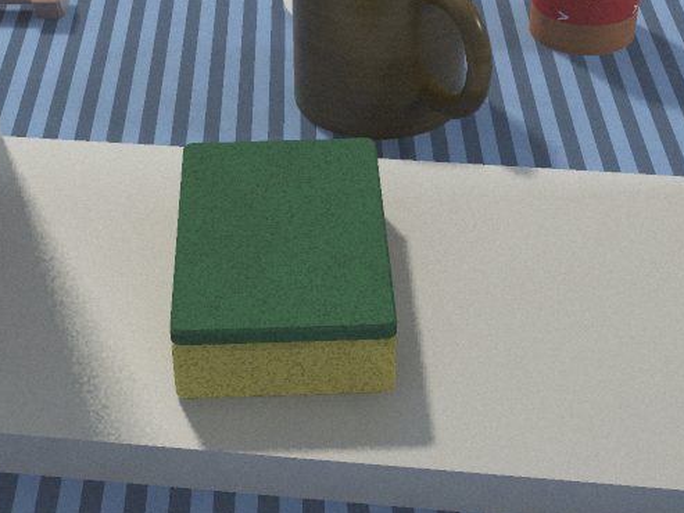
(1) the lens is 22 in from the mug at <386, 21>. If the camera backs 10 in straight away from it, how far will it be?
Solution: 32 in.
